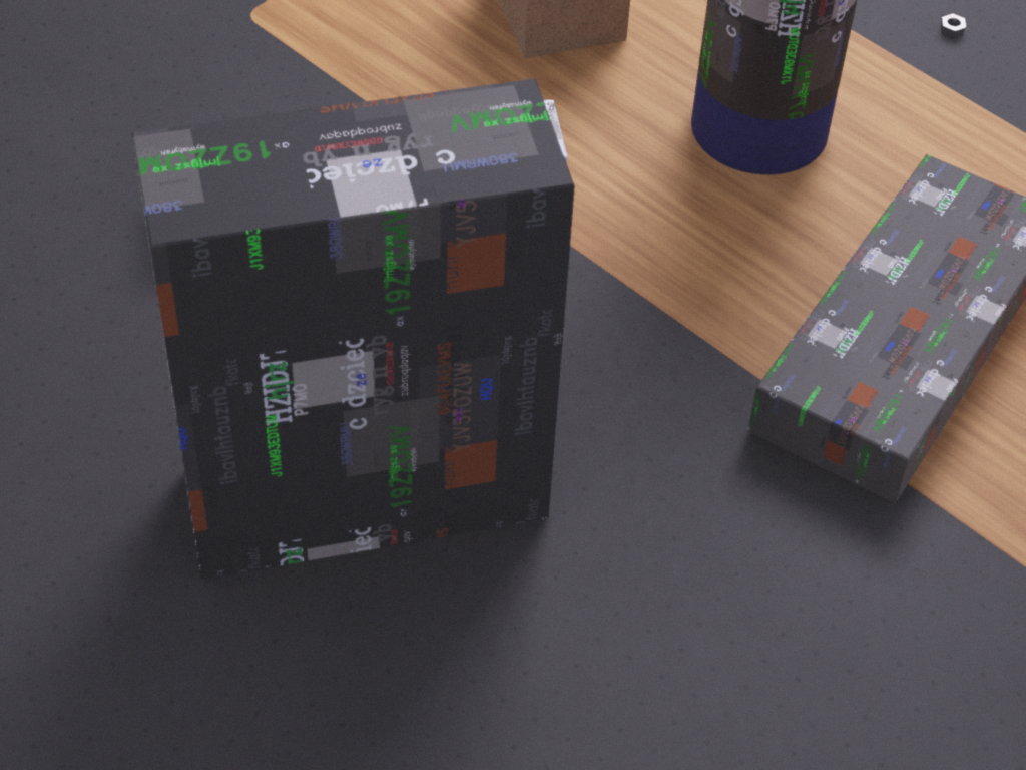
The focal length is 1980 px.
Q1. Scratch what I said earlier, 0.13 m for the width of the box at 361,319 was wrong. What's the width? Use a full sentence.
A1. The width of the box at 361,319 is 0.161 m.

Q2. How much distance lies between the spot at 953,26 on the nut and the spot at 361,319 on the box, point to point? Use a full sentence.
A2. As the crow flies, the spot at 953,26 on the nut to the spot at 361,319 on the box is 0.522 m.

